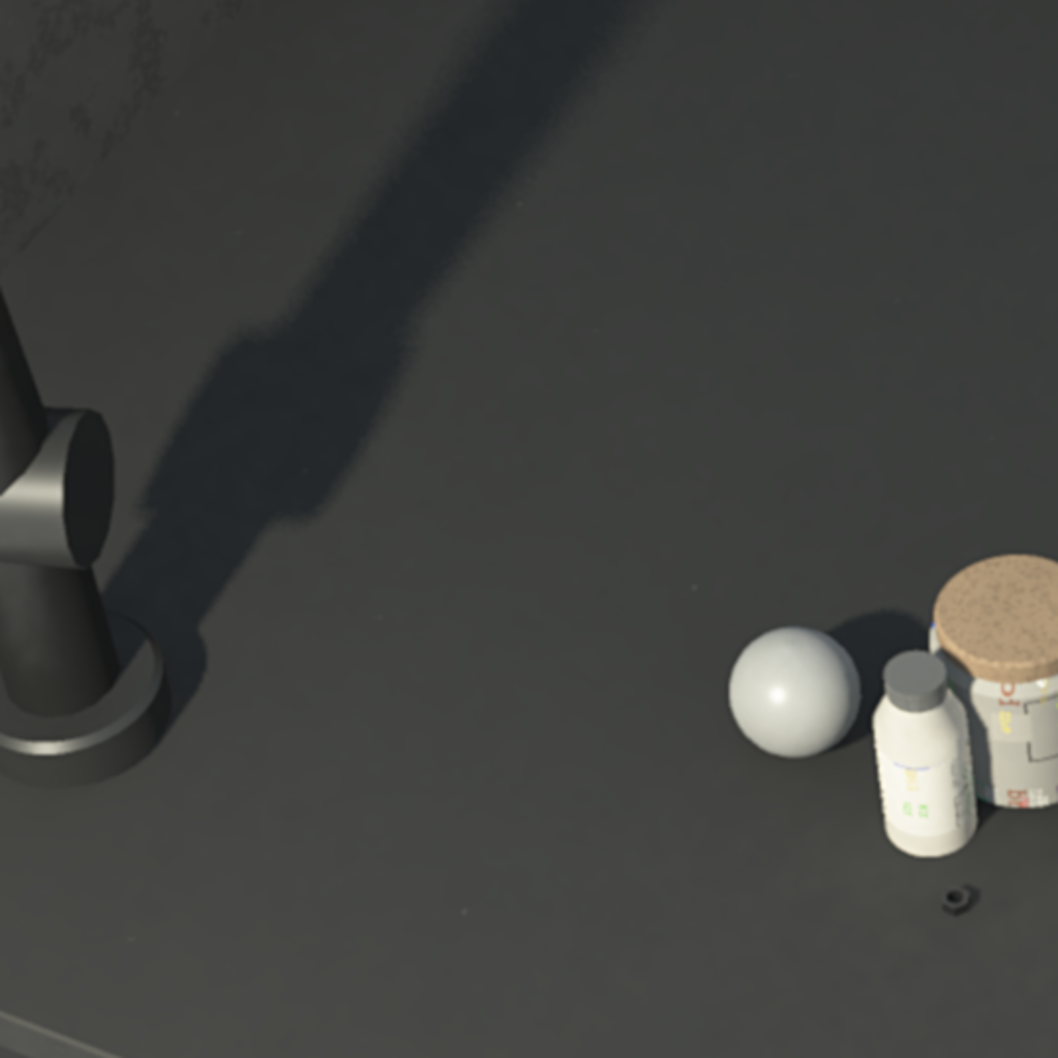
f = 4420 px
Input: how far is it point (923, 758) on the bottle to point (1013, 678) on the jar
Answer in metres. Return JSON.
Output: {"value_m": 0.06}
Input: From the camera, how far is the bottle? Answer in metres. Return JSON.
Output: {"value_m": 2.18}
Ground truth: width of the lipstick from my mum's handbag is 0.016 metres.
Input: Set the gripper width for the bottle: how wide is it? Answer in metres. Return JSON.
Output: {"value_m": 0.04}
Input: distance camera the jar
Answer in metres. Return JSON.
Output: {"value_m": 2.17}
